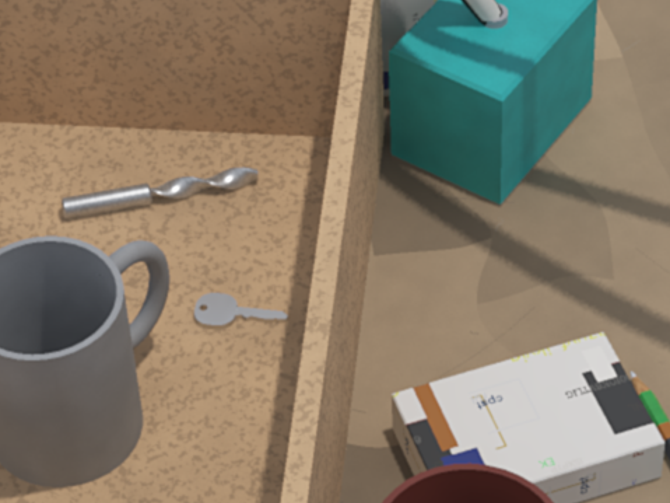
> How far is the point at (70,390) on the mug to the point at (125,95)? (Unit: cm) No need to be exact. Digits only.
23
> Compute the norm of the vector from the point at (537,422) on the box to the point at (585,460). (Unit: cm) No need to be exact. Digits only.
3
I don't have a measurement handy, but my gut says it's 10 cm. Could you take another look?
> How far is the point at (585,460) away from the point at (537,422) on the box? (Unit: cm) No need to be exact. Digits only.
3
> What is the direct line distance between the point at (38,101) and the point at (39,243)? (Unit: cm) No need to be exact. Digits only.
19
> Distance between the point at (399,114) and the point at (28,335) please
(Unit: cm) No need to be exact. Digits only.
23
